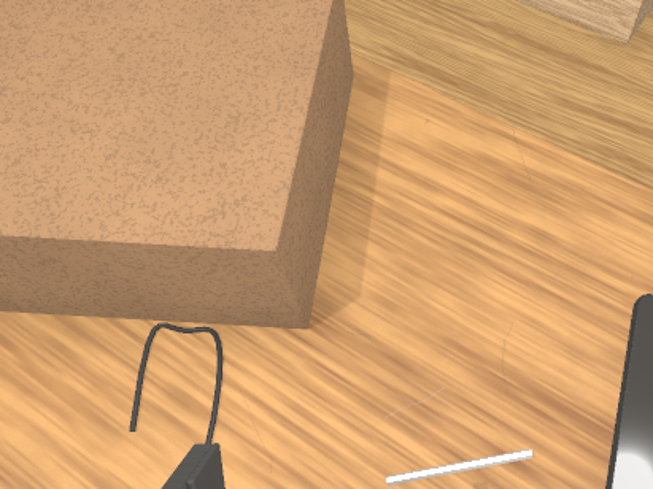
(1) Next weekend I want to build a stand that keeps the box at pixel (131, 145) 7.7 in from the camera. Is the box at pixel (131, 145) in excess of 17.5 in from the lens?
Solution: No
